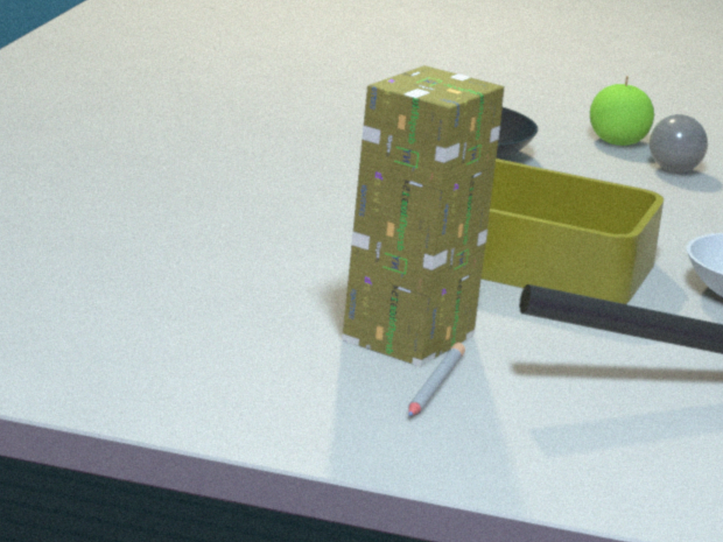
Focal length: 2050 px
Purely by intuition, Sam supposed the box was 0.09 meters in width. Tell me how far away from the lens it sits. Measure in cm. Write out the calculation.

True size ≈ 10.1 cm
Edges: (354, 207), (486, 224)
Apparent size = √((486 - 354)² + (224 - 207)²) = 133 px
Depth = focal length · true size / apparent size = 2050 · 10.1 / 133 = 155.7 cm
